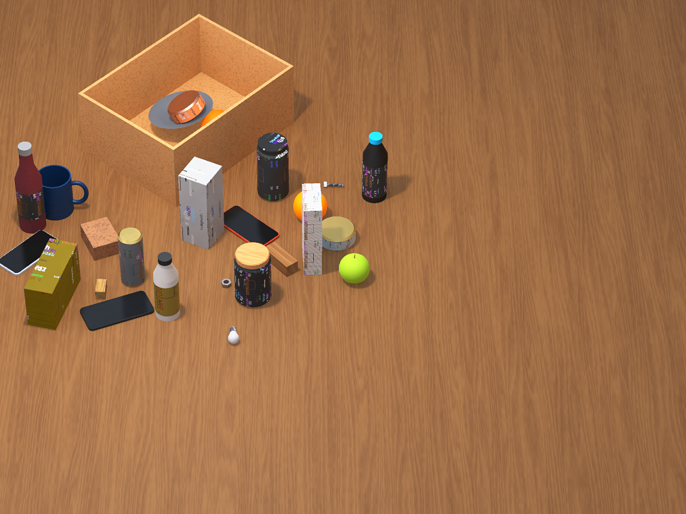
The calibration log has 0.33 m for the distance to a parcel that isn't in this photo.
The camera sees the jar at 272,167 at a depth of 5.25 m.
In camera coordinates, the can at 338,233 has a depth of 5.2 m.
